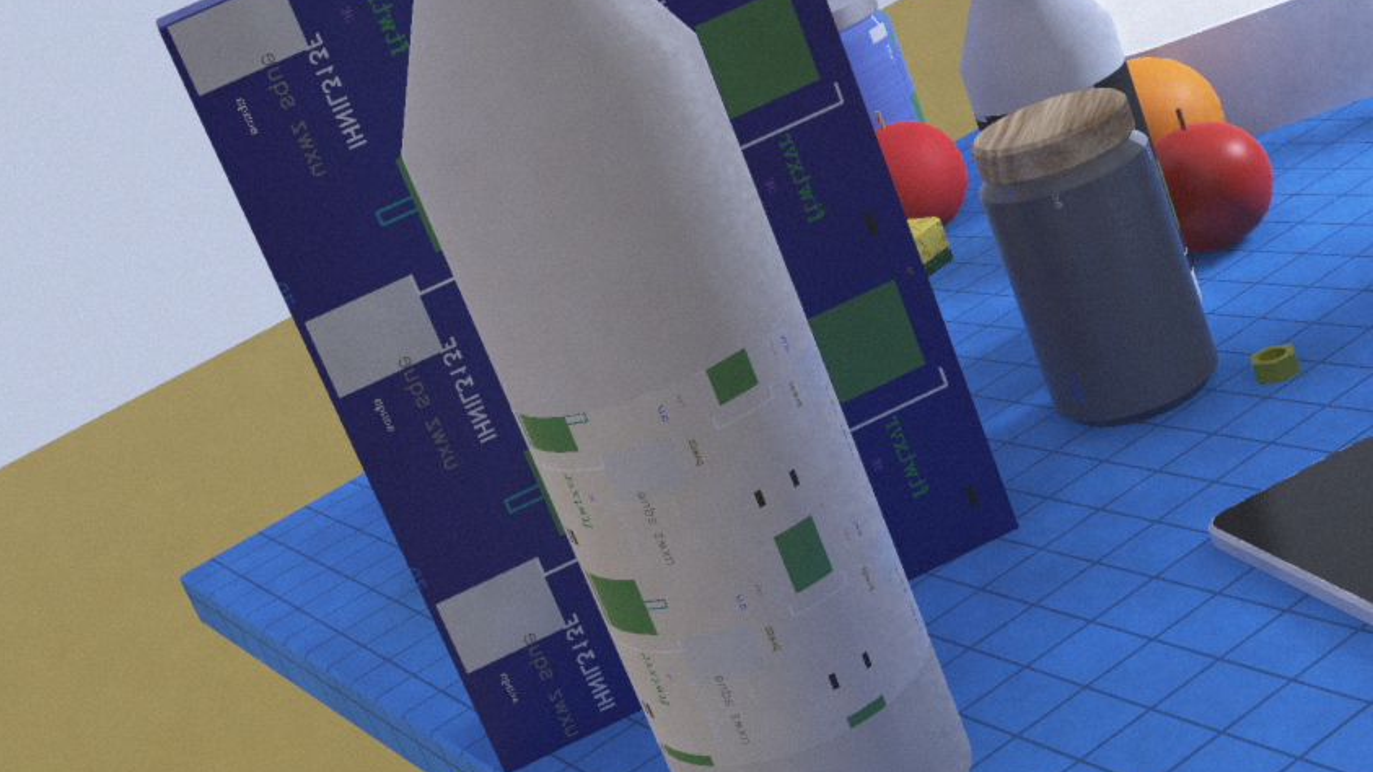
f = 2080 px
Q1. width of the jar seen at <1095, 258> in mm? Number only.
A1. 65

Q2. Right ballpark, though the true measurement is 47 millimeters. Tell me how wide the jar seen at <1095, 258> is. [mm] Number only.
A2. 47

